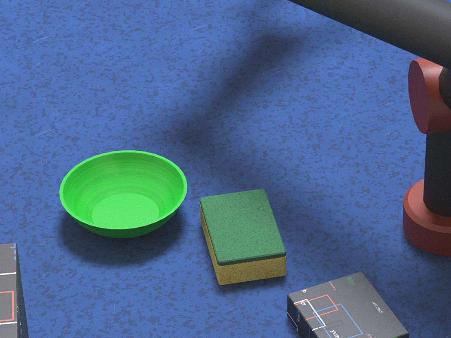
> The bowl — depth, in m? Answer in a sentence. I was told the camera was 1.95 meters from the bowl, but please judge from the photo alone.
The range from the camera to the bowl is 1.7 meters.
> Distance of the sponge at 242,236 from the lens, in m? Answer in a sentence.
The camera sees the sponge at 242,236 at a depth of 1.61 meters.
